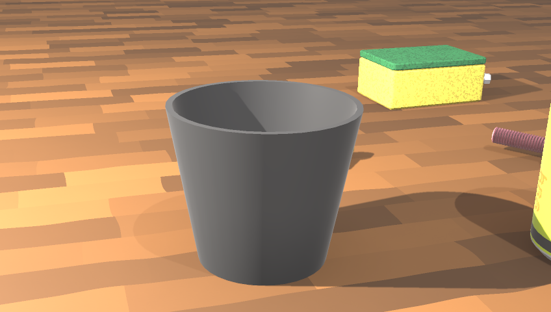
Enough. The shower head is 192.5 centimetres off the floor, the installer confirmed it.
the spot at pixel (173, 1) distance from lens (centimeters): 121.3
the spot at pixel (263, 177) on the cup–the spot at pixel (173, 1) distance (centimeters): 98
